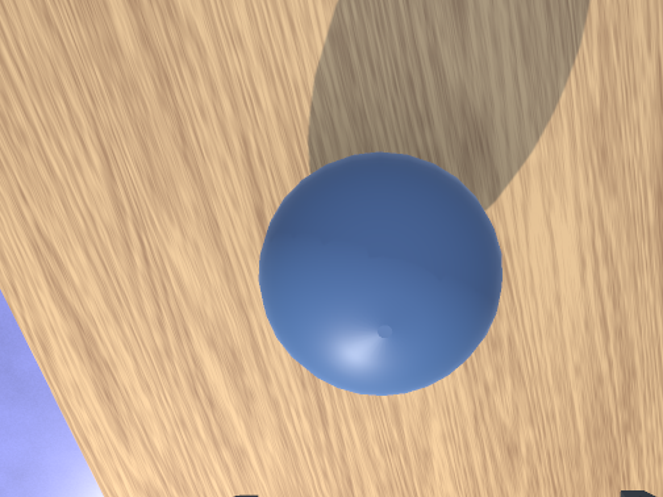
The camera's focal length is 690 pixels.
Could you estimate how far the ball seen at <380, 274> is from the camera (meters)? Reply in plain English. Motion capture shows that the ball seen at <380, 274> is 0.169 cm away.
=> Roughly 0.169 m. The 0.169 cm figure must have the wrong number or unit.
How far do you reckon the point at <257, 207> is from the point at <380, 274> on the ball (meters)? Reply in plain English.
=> Close to 0.079 m.
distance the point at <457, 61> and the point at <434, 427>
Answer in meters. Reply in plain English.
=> Straight line: 0.14 m.
